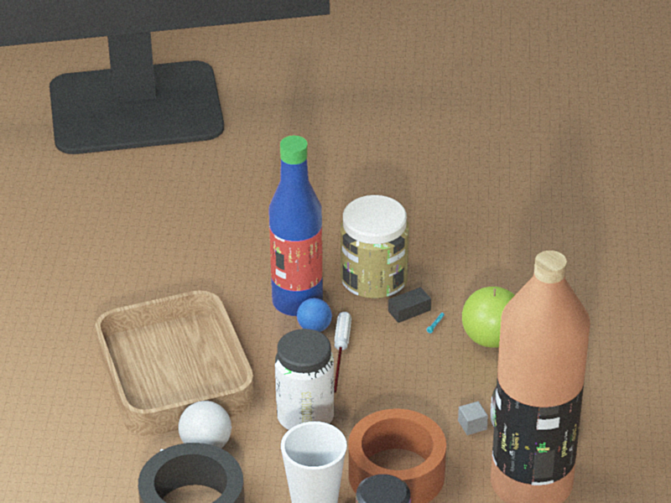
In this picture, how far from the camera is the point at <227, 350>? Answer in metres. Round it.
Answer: 2.3 m.
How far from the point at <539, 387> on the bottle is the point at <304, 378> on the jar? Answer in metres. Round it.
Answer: 0.3 m.
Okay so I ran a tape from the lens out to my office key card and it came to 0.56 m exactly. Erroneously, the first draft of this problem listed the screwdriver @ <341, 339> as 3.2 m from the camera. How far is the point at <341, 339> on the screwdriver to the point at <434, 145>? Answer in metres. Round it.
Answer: 0.4 m.
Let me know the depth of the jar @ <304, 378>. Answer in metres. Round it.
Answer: 2.1 m.
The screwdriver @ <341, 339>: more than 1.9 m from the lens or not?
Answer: Yes.
